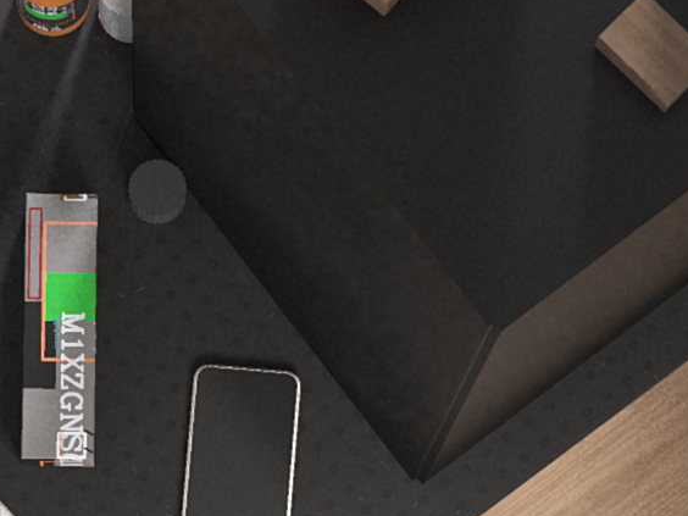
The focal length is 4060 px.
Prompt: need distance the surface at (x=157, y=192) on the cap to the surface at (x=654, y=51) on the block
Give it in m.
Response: 0.69

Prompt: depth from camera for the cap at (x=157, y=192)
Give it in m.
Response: 2.84

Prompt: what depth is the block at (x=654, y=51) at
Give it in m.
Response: 2.23

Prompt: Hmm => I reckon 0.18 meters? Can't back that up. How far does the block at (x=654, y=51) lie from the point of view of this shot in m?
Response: 2.23

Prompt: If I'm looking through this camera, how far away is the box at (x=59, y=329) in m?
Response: 2.81

